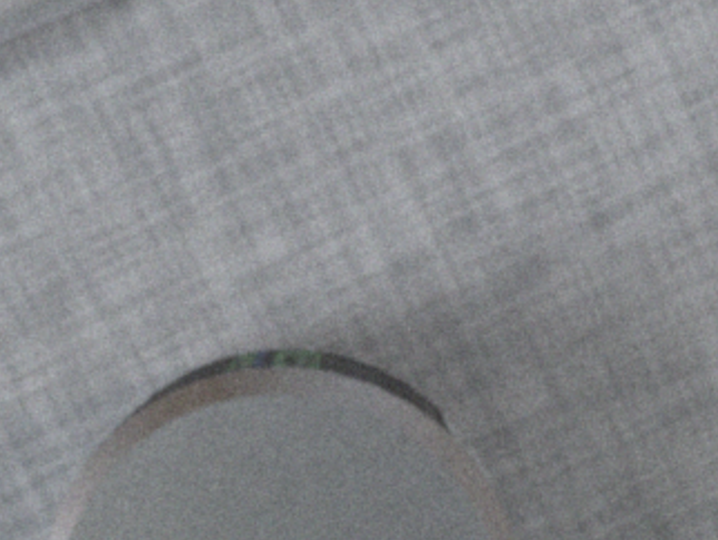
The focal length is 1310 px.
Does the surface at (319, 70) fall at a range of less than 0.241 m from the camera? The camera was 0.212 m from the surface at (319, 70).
yep
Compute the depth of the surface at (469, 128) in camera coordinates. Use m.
0.213 m
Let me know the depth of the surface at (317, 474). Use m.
0.186 m
